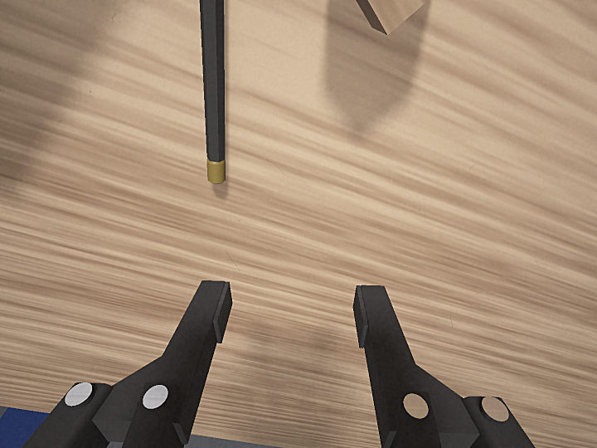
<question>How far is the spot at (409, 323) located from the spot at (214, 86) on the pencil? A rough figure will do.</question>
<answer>About 8 inches.</answer>
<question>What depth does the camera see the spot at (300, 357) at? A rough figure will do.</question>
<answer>About 10 inches.</answer>
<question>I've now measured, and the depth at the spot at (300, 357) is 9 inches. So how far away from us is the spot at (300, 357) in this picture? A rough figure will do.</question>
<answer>9 inches.</answer>
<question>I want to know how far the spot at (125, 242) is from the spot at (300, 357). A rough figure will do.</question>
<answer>About 6 inches.</answer>
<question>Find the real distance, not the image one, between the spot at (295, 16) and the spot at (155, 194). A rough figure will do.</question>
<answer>About 4 inches.</answer>
